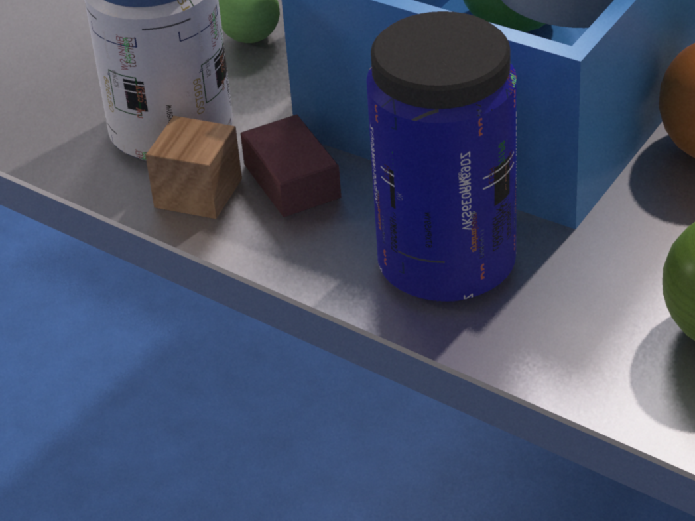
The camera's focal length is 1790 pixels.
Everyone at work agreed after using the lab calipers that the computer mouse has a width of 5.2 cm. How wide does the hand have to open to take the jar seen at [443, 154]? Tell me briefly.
The physical width of the jar seen at [443, 154] comes out to 7.8 cm.

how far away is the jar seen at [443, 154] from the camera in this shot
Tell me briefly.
The jar seen at [443, 154] is at a depth of 94.2 cm.

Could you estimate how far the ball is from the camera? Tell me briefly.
The ball has a depth from the camera of 119.5 cm.

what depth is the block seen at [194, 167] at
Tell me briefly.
The z-distance from the camera to the block seen at [194, 167] is 105.8 cm.

